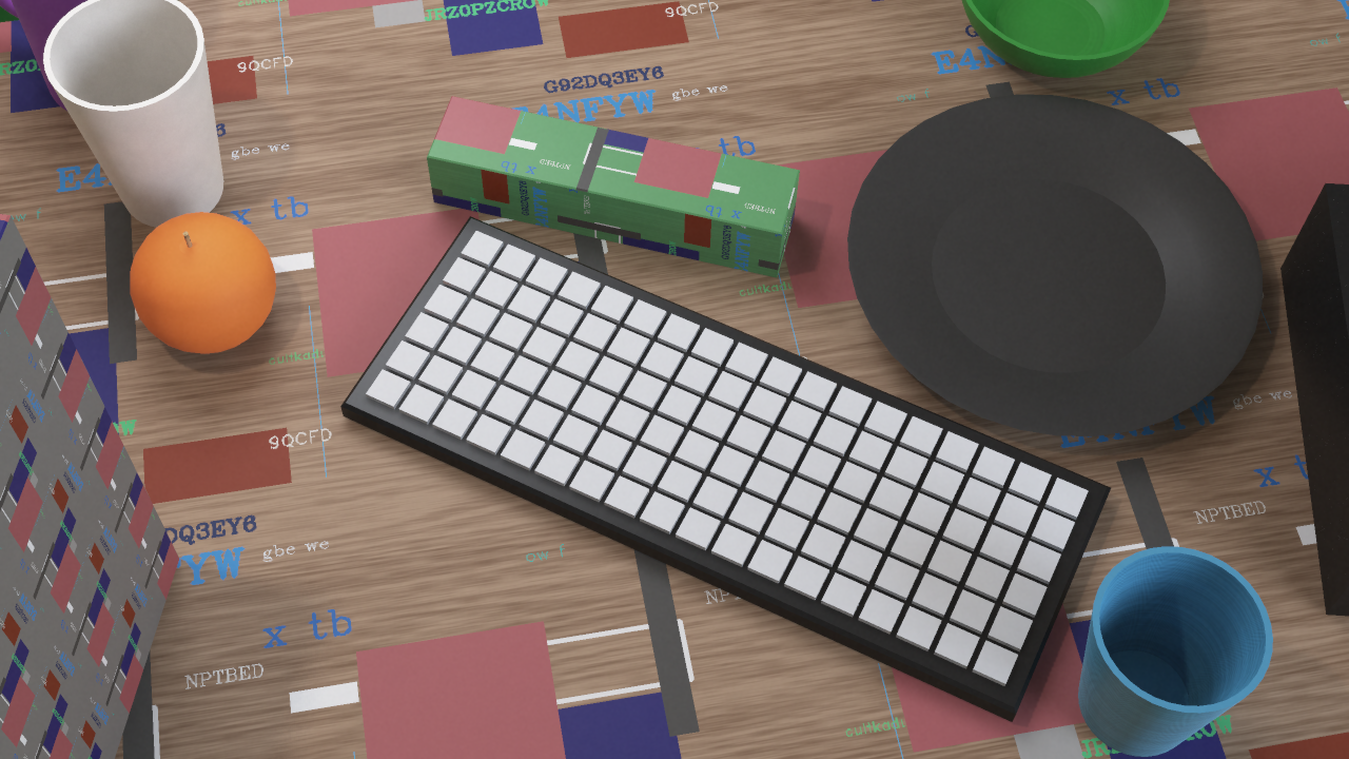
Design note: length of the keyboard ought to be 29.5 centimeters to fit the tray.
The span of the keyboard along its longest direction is 35.6 centimeters.
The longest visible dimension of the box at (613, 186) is 19.2 centimeters.
